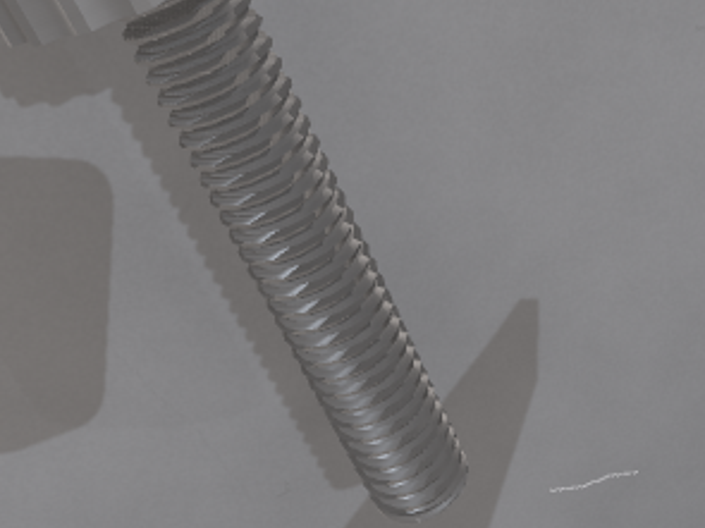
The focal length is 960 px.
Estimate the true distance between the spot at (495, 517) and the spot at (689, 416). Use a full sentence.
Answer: Taking depth into account, the spot at (495, 517) and the spot at (689, 416) are 1.6in apart.
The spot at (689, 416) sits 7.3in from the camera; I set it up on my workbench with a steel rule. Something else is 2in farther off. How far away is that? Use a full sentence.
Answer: It works out to 9.3in.
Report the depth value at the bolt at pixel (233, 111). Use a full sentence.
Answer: The bolt at pixel (233, 111) sits 4.3in from the camera.
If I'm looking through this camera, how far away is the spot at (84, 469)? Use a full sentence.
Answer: Relative to the camera, the spot at (84, 469) sits at a depth of 6.3in.
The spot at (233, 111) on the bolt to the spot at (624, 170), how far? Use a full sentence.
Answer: The distance from the spot at (233, 111) on the bolt to the spot at (624, 170) is 3in.
